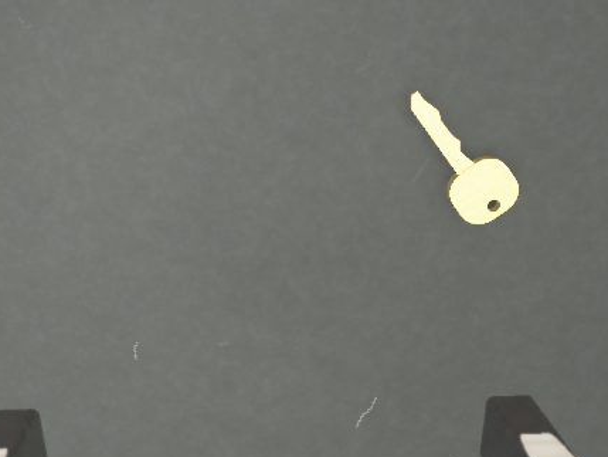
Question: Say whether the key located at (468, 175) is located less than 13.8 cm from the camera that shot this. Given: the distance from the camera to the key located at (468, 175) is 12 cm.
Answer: Yes

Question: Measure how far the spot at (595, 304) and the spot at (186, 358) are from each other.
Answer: 9.9 cm

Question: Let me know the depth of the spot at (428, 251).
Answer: 12.9 cm

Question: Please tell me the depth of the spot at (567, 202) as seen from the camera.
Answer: 12.7 cm

